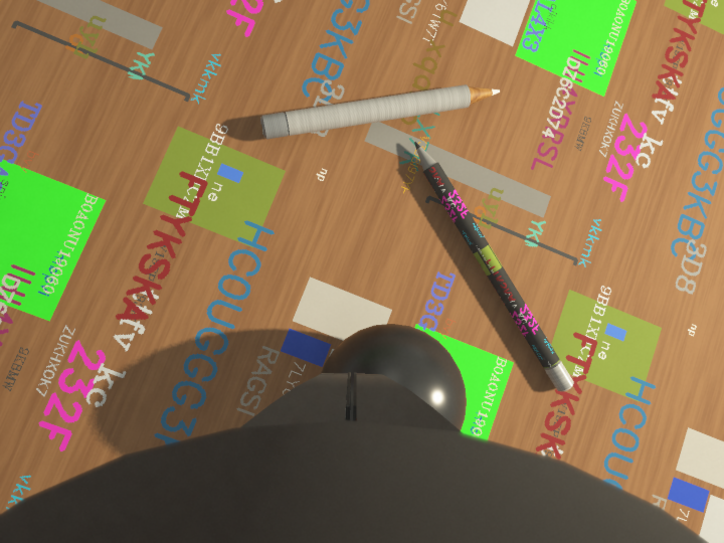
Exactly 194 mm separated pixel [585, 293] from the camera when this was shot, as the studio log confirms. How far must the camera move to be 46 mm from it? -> 148 mm
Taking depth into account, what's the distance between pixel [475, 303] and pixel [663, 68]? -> ~118 mm
